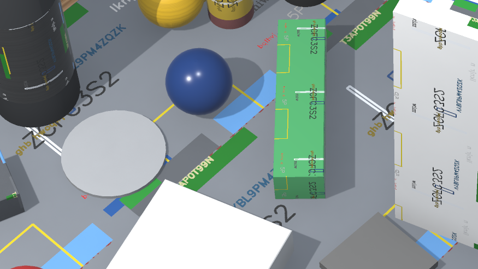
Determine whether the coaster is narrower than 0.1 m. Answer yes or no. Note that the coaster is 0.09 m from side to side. Yes.
